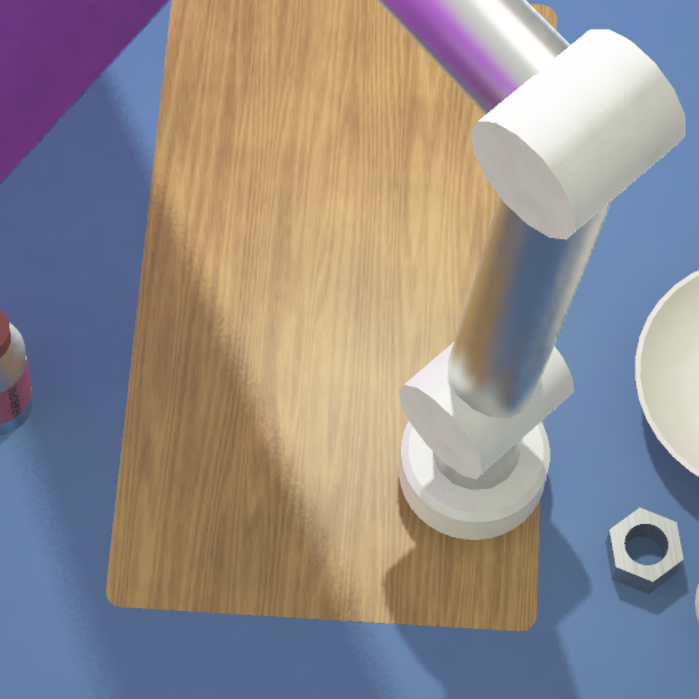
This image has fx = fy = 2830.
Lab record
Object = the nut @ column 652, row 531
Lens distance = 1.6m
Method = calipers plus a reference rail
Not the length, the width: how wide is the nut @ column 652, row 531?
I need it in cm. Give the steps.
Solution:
Depth ≈ 160.0 cm (from the question)
Endpoints: (607, 536), (680, 565)
Span in pixels = √((680 - 607)² + (565 - 536)²) = 79 px
Physical span = depth × span in pixels / focal length = 160.0 × 79 / 2830 = 4.5 cm
